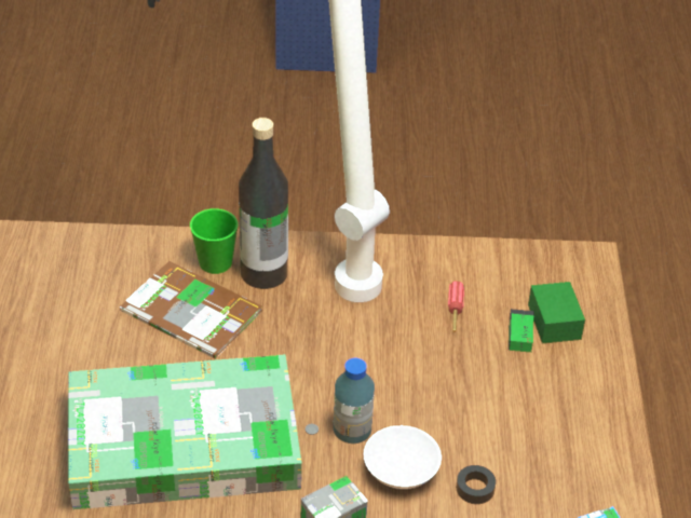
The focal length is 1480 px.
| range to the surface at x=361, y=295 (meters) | 2.3 |
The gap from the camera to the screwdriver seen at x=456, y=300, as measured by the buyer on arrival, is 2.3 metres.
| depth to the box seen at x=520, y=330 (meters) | 2.3 |
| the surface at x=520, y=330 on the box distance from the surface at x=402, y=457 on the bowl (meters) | 0.3 |
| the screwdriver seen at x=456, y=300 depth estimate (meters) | 2.3 |
